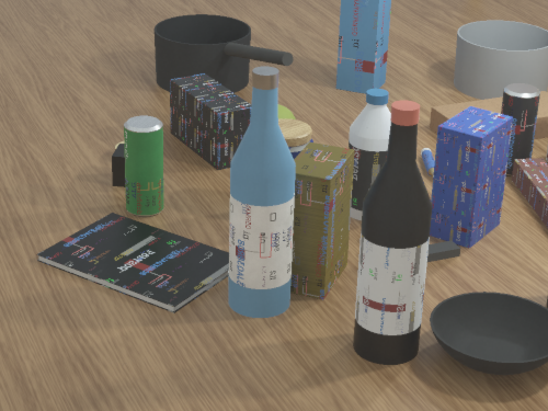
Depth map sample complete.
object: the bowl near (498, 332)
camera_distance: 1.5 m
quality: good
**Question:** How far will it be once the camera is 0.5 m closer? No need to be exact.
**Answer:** 1 m

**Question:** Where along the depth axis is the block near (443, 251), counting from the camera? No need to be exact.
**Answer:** 1.7 m

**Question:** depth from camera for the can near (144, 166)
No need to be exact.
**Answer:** 1.7 m

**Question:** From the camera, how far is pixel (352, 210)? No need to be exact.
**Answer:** 1.8 m

